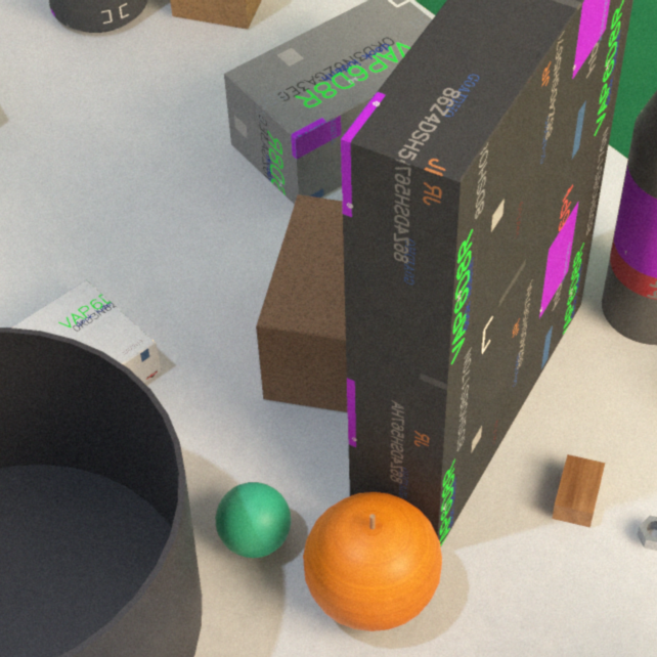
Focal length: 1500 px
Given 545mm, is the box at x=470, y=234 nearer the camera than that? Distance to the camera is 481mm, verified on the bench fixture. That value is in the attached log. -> yes
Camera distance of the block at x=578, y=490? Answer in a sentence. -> The block at x=578, y=490 is at a depth of 629mm.
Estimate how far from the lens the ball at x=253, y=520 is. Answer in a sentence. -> The scene depth at the ball at x=253, y=520 is 601mm.
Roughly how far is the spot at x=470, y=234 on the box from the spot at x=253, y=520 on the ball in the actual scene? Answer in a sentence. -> The distance from the spot at x=470, y=234 on the box to the spot at x=253, y=520 on the ball is 173mm.
